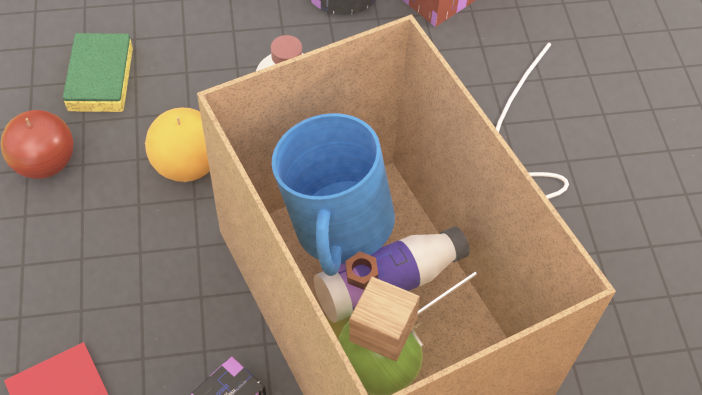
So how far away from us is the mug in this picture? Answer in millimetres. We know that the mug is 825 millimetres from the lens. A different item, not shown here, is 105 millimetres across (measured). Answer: 825 mm
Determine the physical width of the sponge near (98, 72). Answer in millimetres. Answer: around 64 mm
